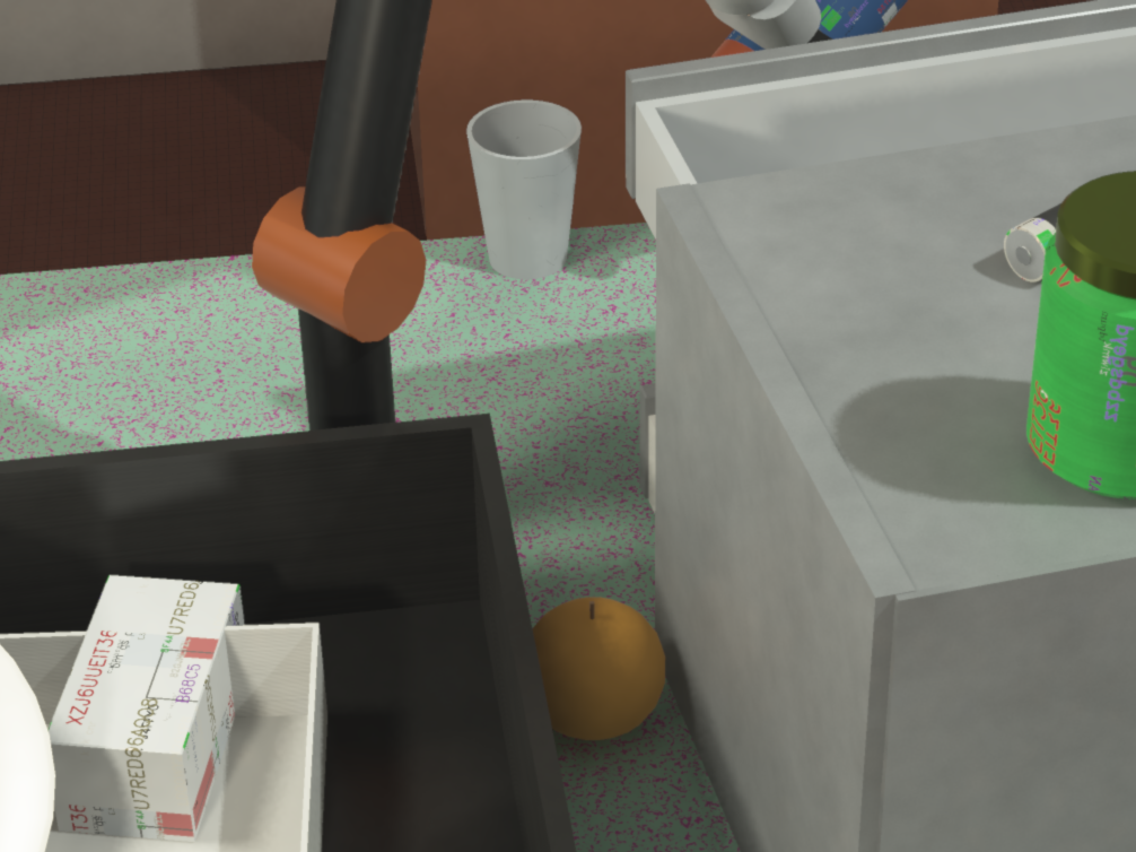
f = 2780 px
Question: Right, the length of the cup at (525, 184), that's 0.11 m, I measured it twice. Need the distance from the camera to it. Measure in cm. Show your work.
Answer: Real span ≈ 11.0 cm (given)
Opposite edges: (523, 101), (523, 278)
Apparent span = 278 - 101 = 177 px
Depth = focal length * real span / apparent span = 2780 * 11.0 / 177 = 172.8 cm
